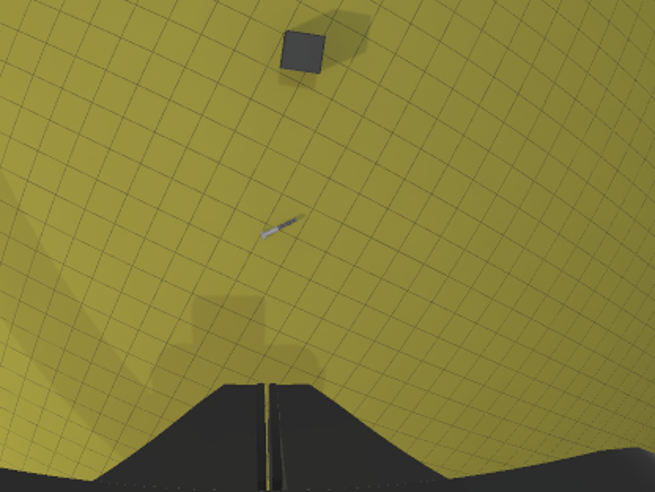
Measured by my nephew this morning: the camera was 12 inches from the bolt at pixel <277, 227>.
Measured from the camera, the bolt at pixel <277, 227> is 12 inches away.
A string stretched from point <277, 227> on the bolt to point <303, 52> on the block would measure 4.1 inches.
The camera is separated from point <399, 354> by 13.9 inches.
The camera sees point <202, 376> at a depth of 13.3 inches.
